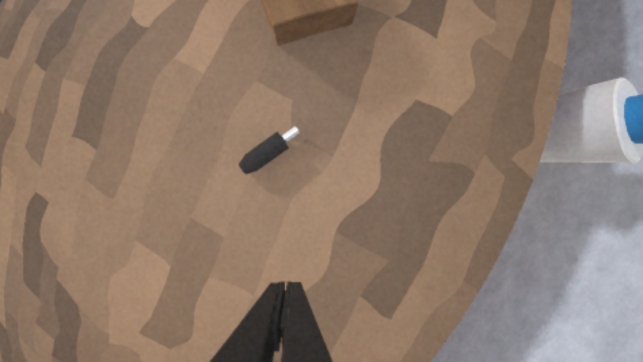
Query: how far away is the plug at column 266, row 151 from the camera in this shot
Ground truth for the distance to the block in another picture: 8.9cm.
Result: 16.4cm
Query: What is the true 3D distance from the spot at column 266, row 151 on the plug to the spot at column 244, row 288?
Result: 9.2cm
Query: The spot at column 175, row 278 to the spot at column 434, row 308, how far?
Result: 18.8cm
